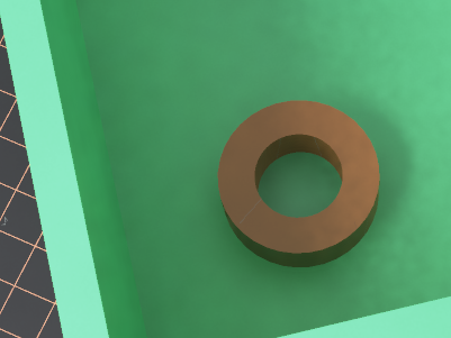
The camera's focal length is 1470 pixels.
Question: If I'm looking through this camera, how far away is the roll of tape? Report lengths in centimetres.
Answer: ~53.9 centimeters.

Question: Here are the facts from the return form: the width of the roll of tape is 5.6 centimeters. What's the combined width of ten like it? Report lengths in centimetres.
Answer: 56 centimeters.

